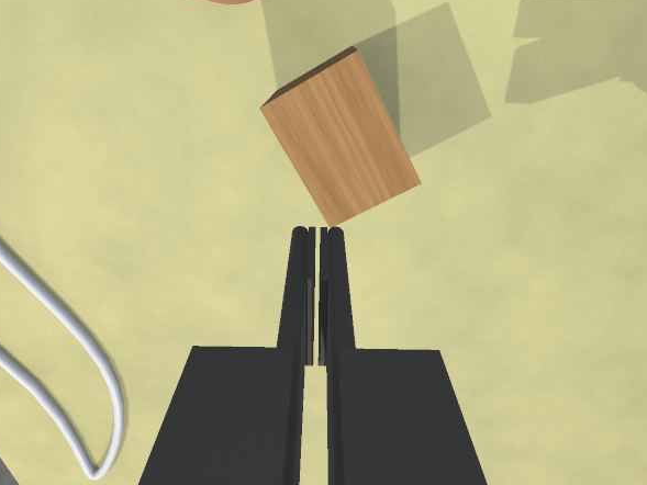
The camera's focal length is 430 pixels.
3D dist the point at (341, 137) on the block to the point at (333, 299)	92 millimeters
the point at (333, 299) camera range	76 millimeters
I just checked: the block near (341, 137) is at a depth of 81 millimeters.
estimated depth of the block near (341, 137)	81 millimeters
